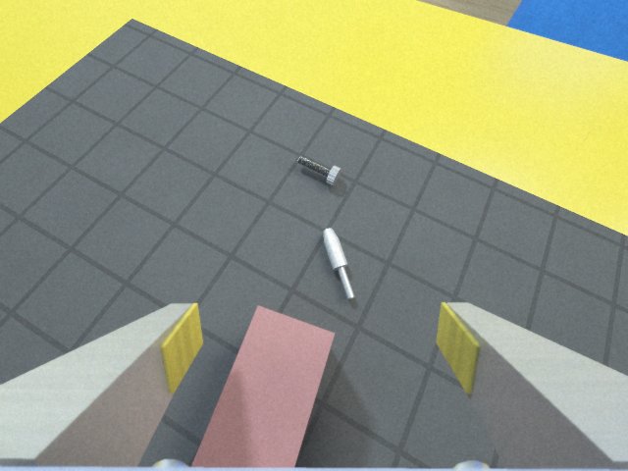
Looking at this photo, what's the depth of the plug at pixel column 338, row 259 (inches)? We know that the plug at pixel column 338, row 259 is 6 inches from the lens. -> It's 6 inches.
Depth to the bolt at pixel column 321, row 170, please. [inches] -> The camera is 7 inches from the bolt at pixel column 321, row 170.
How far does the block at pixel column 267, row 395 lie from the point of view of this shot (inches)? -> It's 4 inches away.
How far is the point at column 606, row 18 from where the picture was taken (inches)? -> That's 35 inches.
